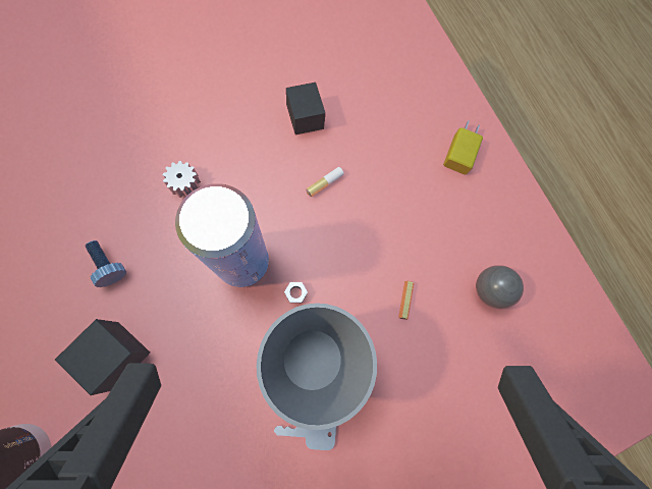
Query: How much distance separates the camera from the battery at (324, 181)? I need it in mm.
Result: 399 millimeters.
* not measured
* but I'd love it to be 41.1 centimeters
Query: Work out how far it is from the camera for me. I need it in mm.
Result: 399 millimeters.
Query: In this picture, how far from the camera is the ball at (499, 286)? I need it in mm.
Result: 351 millimeters.
